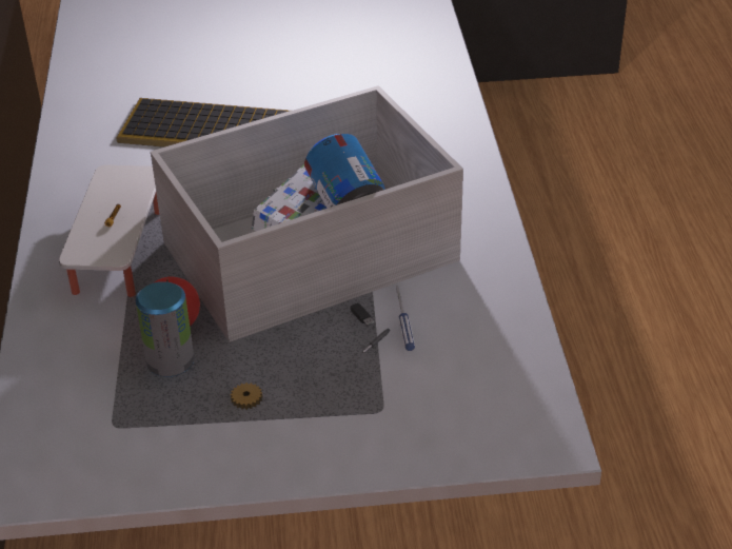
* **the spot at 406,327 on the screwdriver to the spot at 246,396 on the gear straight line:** 0.25 m
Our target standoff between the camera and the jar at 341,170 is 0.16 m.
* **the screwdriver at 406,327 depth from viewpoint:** 1.82 m
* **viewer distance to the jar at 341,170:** 1.82 m
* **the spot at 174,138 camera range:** 2.2 m
